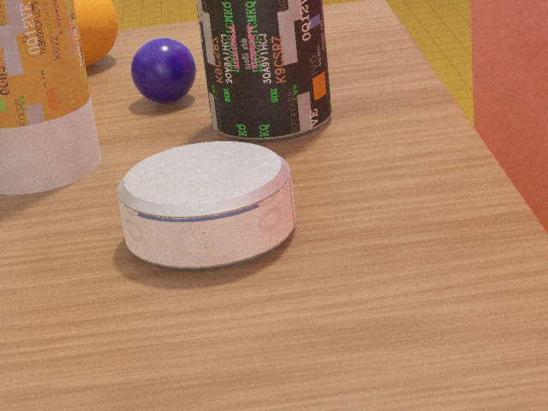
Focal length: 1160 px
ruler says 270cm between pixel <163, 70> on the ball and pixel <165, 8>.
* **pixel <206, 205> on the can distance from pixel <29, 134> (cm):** 14.4
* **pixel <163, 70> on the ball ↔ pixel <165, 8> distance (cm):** 270
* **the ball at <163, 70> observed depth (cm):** 69.4
